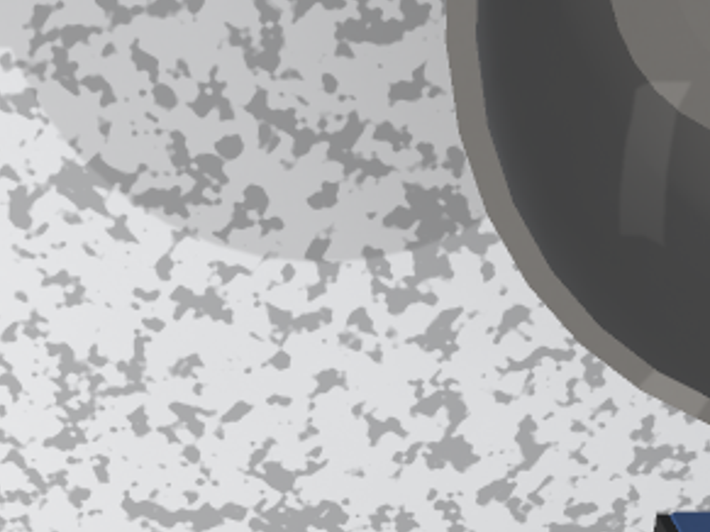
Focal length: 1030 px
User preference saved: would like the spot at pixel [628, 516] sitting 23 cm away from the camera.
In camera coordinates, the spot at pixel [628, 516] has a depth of 18.1 cm.
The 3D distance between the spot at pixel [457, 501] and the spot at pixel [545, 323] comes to 3.6 cm.
